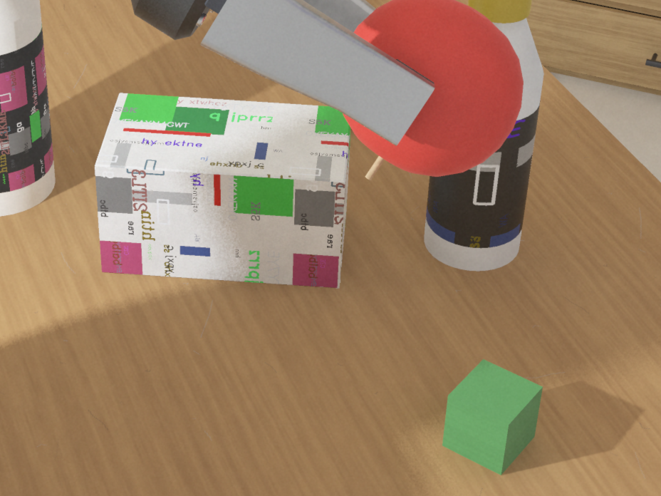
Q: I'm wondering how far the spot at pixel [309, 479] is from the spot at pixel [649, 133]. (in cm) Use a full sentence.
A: In the real scene, the spot at pixel [649, 133] and the spot at pixel [309, 479] are separated by 195 cm, point to point.
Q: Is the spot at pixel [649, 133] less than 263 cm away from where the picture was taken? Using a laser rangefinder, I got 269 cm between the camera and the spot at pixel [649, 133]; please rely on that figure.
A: no
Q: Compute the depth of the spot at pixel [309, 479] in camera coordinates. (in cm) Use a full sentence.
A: The camera sees the spot at pixel [309, 479] at a depth of 71 cm.
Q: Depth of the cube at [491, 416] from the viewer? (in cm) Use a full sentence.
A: Relative to the camera, the cube at [491, 416] sits at a depth of 70 cm.
